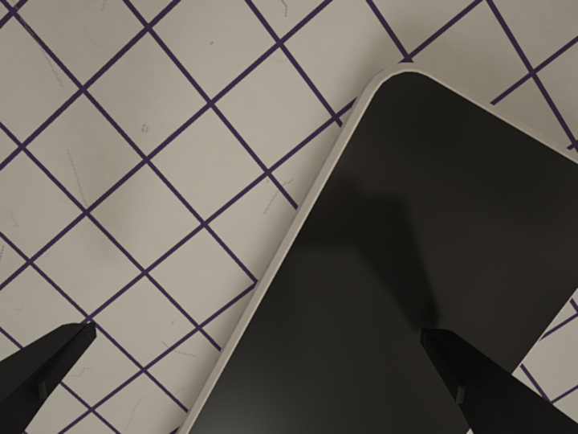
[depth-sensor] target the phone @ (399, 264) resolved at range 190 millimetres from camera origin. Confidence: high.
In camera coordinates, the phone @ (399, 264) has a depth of 190 millimetres.
